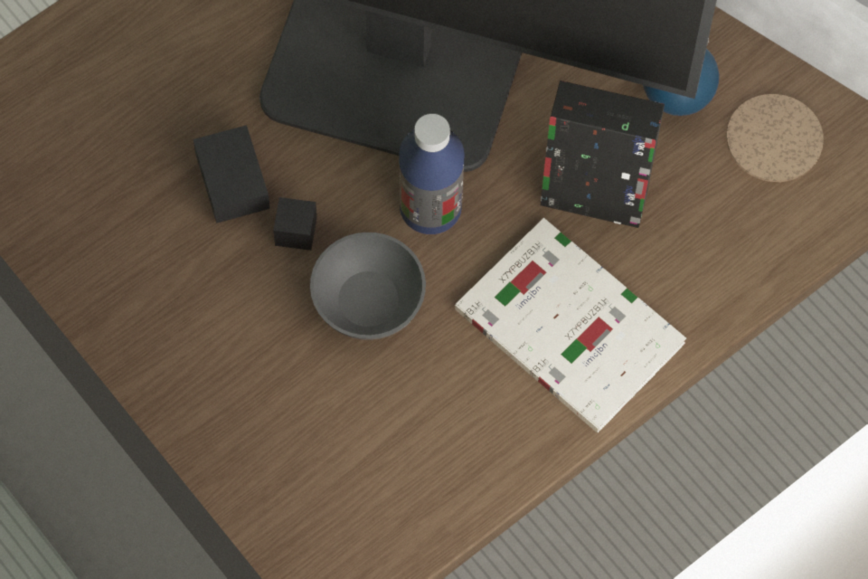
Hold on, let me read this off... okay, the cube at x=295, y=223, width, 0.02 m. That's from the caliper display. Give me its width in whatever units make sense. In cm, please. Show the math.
Physical size = 2.0 cm (as stated)
Answer: 2.0 cm
